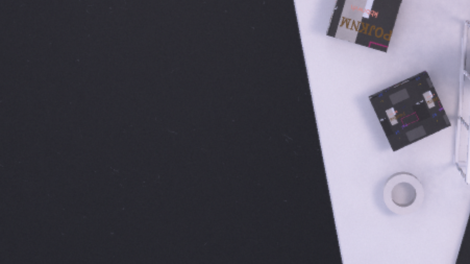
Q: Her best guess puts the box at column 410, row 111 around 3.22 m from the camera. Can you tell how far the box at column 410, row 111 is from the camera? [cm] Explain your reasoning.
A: Physical size ≈ 7.8 cm
Opposite edges: (381, 123), (438, 97)
Size in pixels = √((438 − 381)² + (123 − 97)²) = 63 px
Focal length ≈ 1500 px
Depth = focal length × physical size ÷ size in pixels = 1500 × 7.8 ÷ 63 = 185.7 cm
